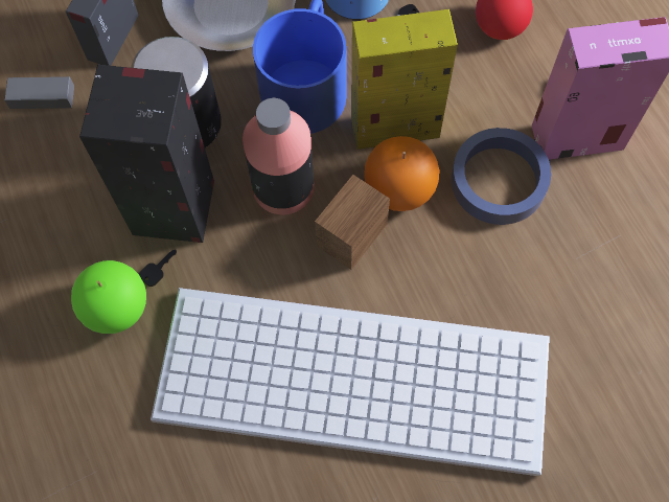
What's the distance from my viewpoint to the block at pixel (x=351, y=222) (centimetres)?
88.2

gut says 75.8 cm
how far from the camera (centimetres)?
88.2

